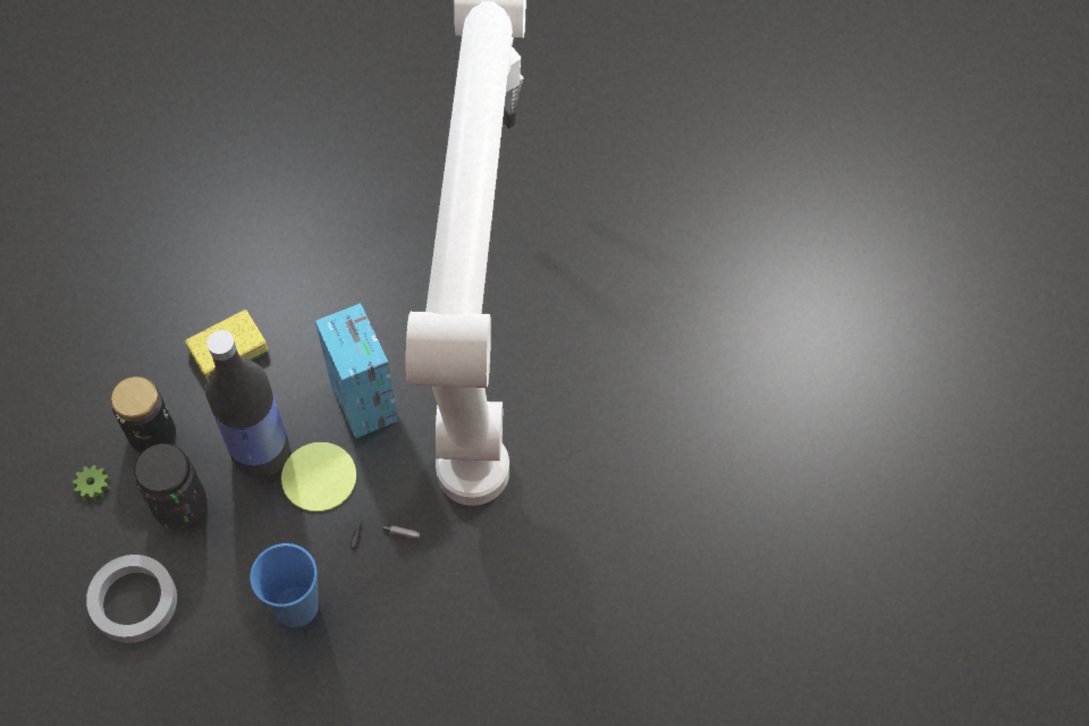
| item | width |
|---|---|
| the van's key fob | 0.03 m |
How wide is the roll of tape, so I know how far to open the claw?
0.1 m

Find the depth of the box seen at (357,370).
1.96 m

